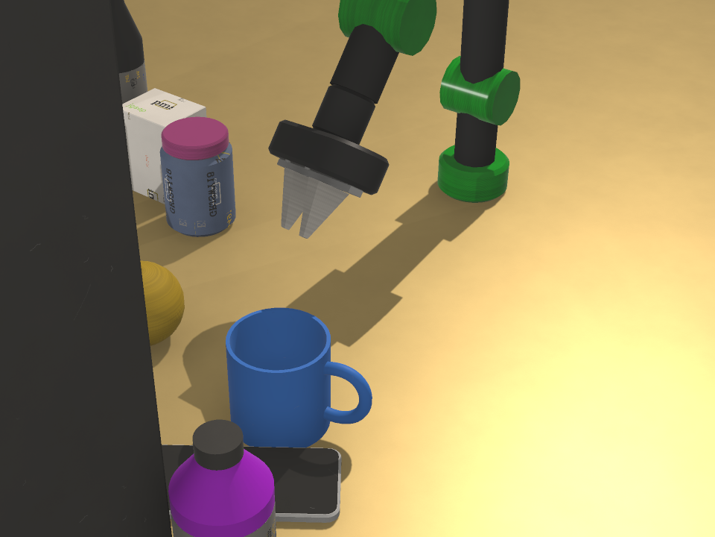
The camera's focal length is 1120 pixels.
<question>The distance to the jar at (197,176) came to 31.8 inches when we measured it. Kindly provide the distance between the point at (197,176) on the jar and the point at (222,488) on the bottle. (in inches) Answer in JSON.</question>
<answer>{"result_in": 13.5}</answer>
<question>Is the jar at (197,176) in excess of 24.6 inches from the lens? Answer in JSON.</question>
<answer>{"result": true}</answer>
